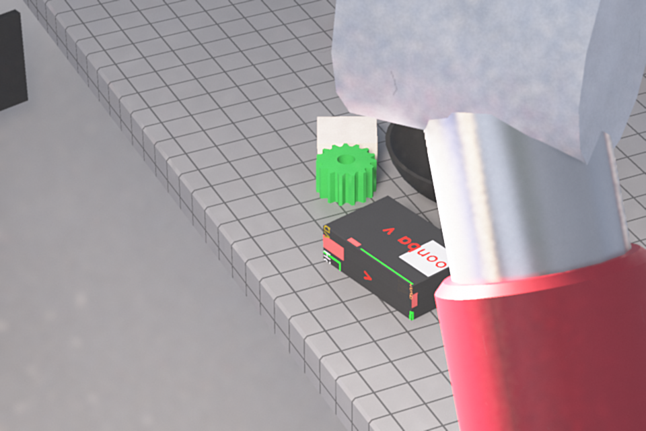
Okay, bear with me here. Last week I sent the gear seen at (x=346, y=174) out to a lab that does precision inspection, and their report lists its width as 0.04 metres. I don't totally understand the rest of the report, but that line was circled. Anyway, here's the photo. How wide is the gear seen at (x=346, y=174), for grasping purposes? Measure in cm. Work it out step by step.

True size ≈ 4.0 cm (from the question)
No estimate is needed, so the answer is 4.0 cm.
